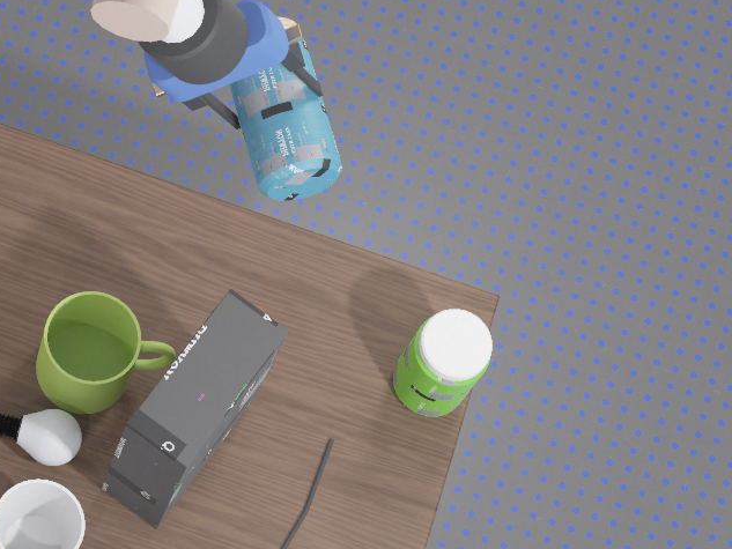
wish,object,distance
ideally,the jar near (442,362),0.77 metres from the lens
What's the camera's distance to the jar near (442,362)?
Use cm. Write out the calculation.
Physical span ≈ 7.0 cm
Edge pixels: (412, 339), (473, 385)
Span in the image = sqrt((473 - 412)^2 + (385 - 339)^2) = 76 px
Focal length ≈ 2800 px
Distance from the camera = focal length * physical span / span in the image = 2800 * 7.0 / 76 = 257.9 cm
